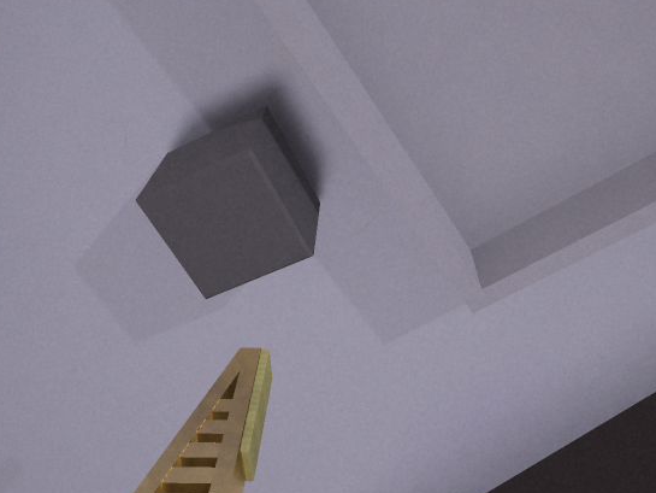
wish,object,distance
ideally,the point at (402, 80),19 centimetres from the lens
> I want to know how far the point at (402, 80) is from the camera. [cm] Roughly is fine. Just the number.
22
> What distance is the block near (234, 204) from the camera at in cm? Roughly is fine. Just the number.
20
